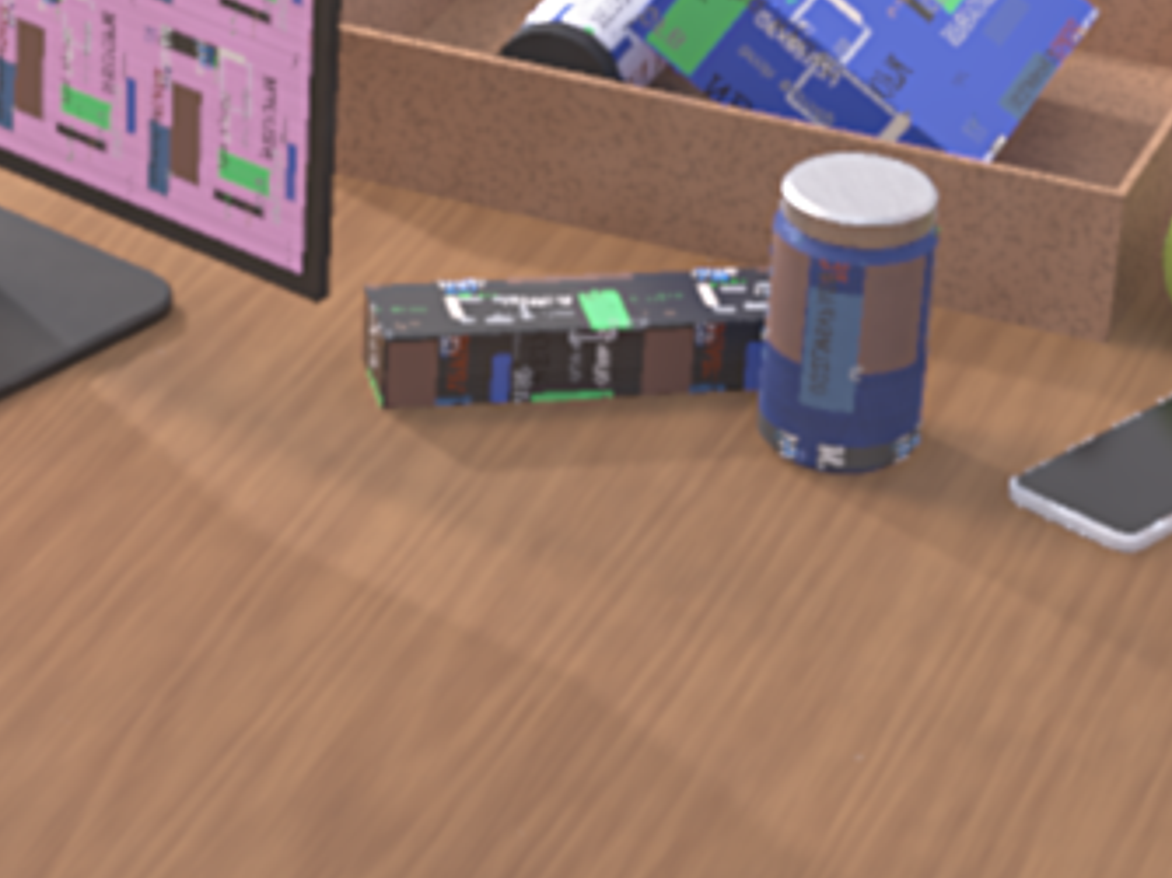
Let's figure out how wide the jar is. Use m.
0.07
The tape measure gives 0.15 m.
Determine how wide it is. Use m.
0.15
